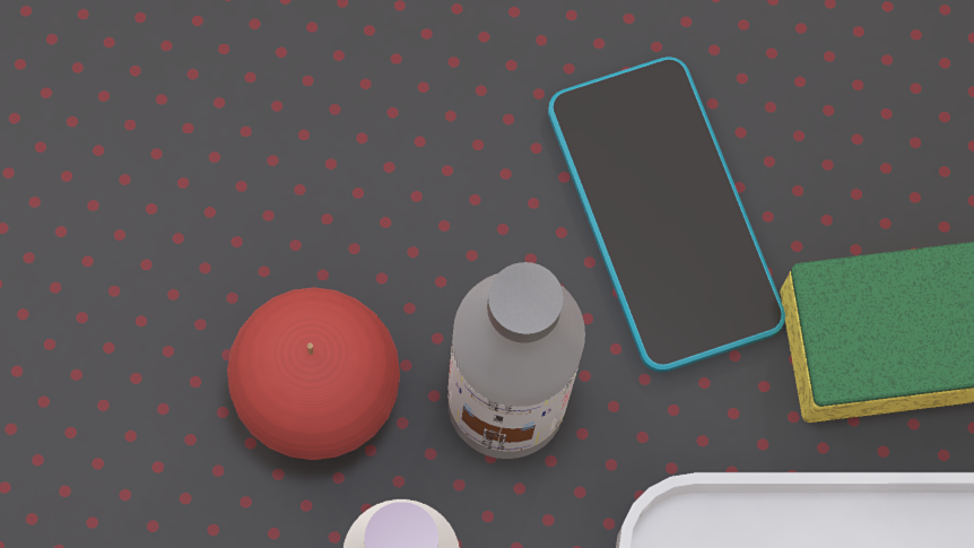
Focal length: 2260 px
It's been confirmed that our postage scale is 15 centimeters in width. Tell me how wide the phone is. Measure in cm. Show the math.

Distance ~ 107.8 cm
Edges: (595, 240), (735, 187)
Size in the image = sqrt((735 - 595)**2 + (240 - 187)**2) = 150 px
Actual size = distance * size in the image / focal length = 107.8 * 150 / 2260 = 7.2 cm
